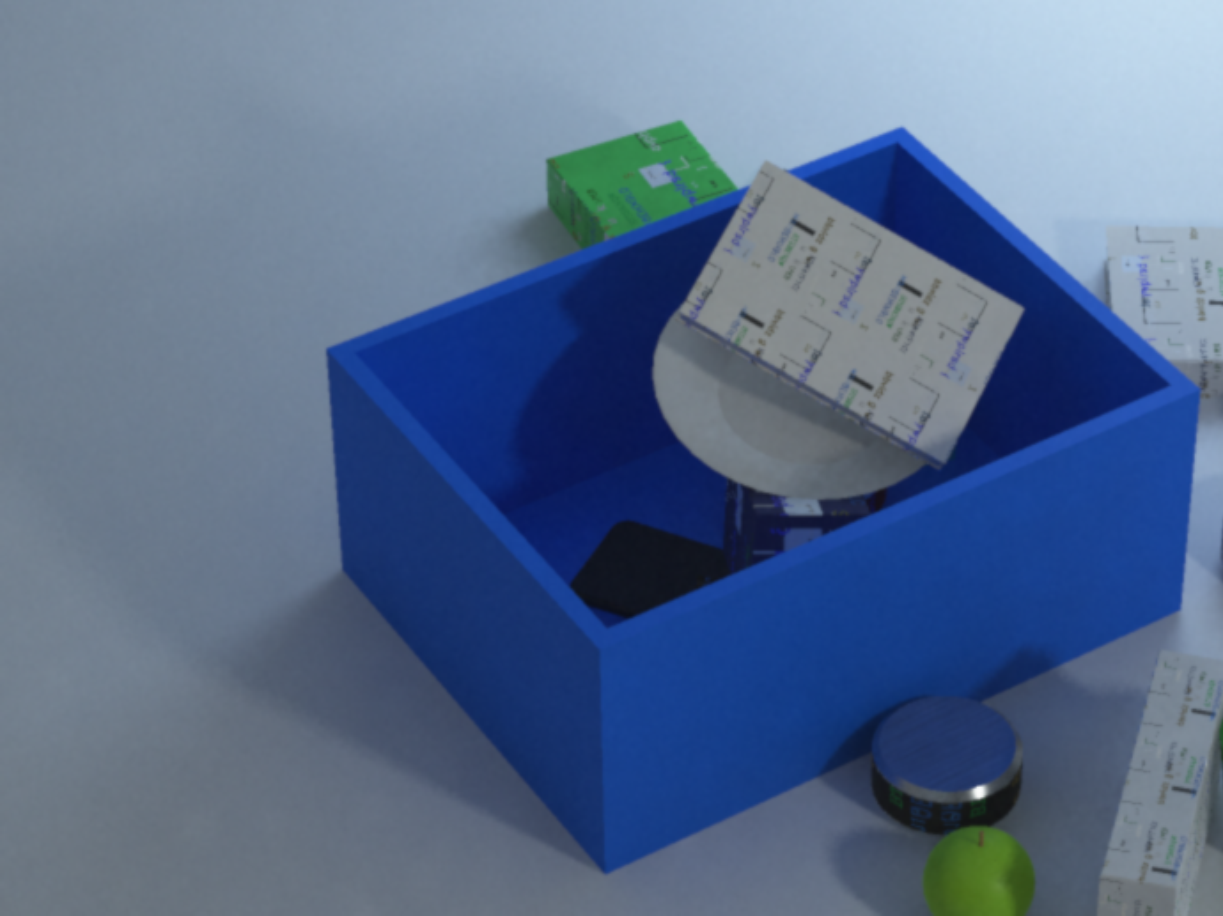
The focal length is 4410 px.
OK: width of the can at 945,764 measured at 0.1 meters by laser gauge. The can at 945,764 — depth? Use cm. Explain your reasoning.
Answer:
Real size = 10.0 cm (from the question)
Edge pixels: (872, 766), (1021, 766)
Size in pixels = 1021 - 872 = 149 px
Depth = focal length · real size / size in pixels = 4410 · 10.0 / 149 = 296.0 cm
